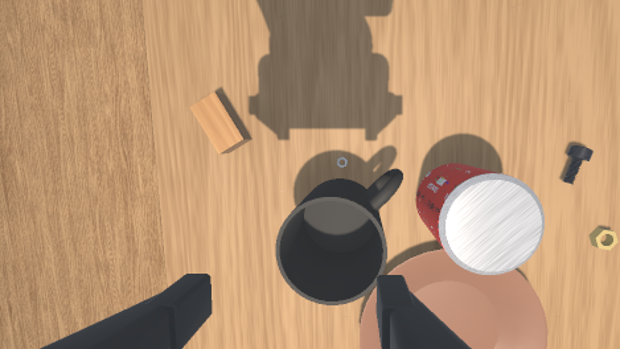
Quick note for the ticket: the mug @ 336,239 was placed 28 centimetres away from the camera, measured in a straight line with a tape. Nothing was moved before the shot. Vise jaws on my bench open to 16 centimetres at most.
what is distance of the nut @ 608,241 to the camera 25 centimetres
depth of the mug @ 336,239 28 centimetres
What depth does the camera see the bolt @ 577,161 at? 24 centimetres
